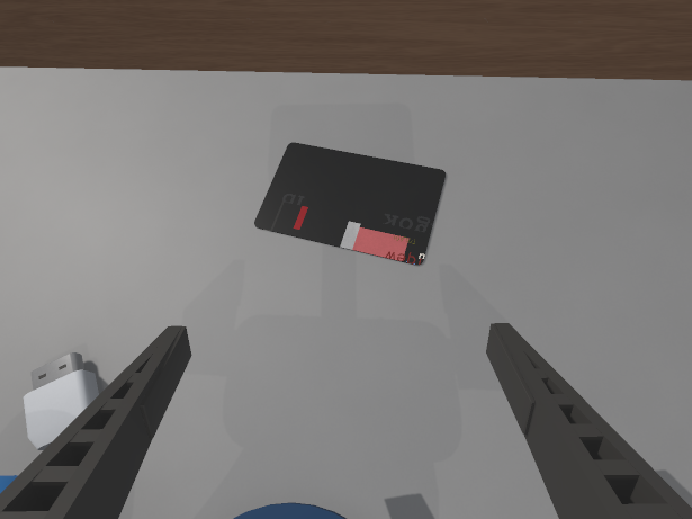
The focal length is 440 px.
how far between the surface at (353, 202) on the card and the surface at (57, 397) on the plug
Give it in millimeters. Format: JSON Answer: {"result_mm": 155}
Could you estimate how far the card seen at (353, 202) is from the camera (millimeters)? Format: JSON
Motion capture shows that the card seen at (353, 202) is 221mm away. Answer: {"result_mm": 221}
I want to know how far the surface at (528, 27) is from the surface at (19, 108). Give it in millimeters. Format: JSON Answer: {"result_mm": 414}
